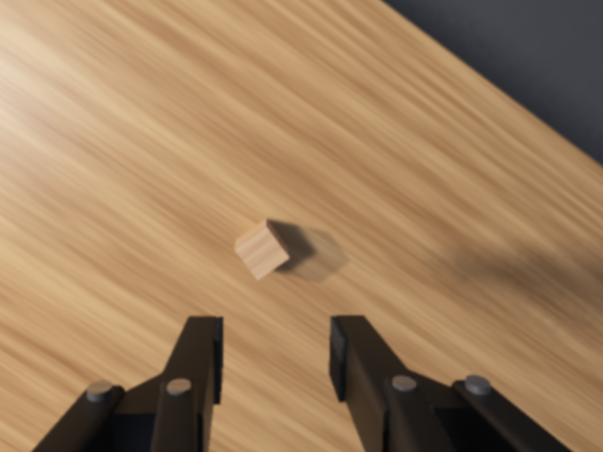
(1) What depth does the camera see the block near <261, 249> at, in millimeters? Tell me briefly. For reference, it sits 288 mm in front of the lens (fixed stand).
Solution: 288 mm from the camera.
